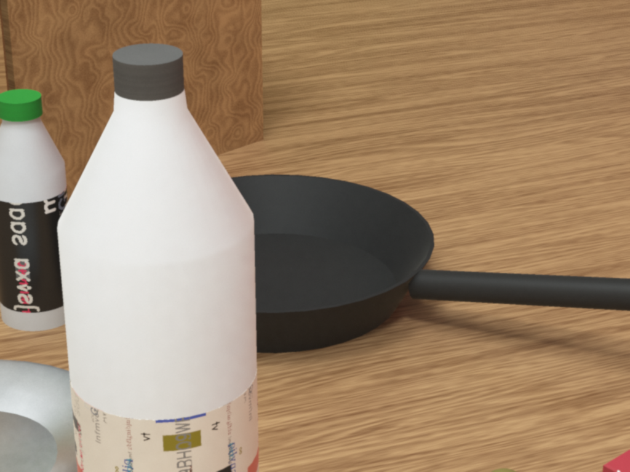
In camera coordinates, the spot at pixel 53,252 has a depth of 1014 mm.
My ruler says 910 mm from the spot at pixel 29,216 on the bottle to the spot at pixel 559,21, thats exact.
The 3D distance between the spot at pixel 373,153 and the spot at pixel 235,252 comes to 723 mm.
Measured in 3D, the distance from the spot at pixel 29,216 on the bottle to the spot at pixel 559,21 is 910 mm.
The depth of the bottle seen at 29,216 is 991 mm.
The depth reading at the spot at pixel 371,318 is 1008 mm.
